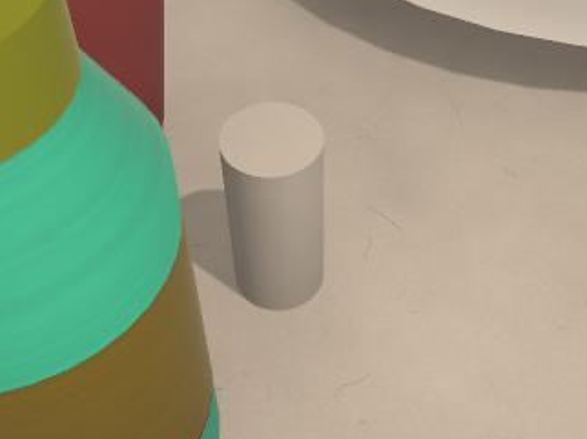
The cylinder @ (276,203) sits 154 millimetres from the camera.
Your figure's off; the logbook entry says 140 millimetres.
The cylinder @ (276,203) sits 140 millimetres from the camera.
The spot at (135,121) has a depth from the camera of 99 millimetres.
